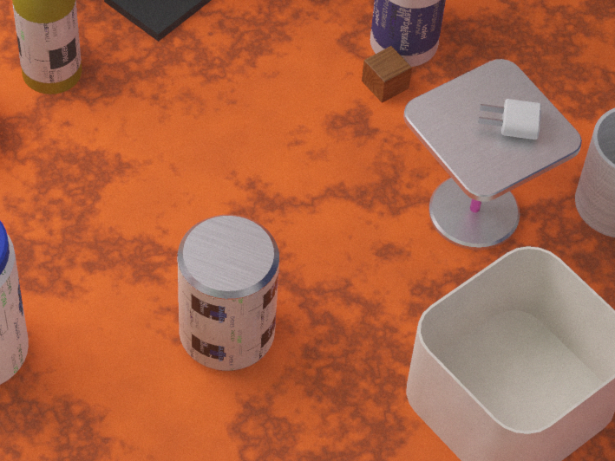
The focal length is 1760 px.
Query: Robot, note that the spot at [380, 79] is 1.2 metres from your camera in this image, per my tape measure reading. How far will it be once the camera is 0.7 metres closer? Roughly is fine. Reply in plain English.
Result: Going by the figure you gave, it's 0.5 metres.
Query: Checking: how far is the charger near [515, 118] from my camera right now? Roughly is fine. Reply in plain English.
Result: The range from the camera to the charger near [515, 118] is 1.1 metres.
